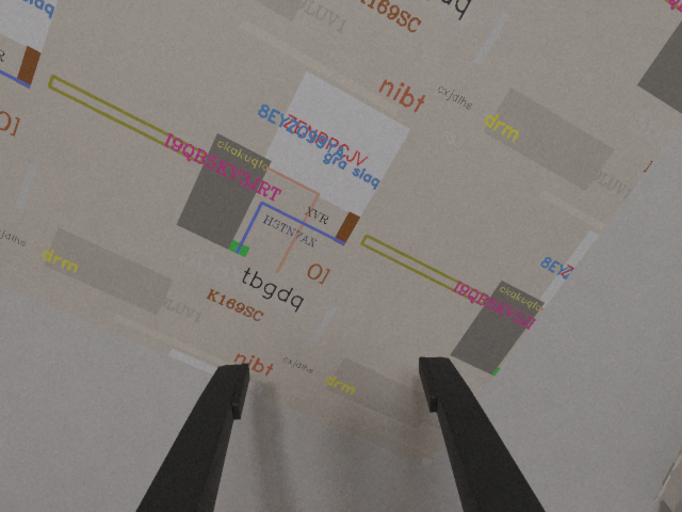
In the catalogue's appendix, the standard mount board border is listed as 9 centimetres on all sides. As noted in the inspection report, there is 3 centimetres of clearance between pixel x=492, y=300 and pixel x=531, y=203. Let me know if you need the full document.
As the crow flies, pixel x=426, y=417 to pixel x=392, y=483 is 3 centimetres.
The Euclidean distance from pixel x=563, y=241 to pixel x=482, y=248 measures 2 centimetres.
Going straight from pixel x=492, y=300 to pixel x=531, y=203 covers 3 centimetres.
